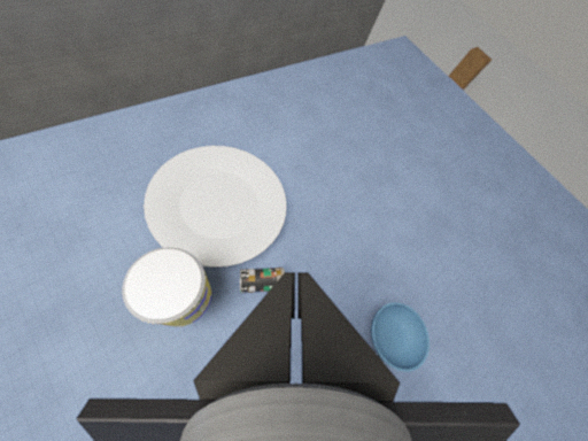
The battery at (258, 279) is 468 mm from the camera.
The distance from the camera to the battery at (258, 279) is 468 mm.
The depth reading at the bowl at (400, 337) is 524 mm.
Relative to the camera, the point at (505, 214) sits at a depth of 753 mm.
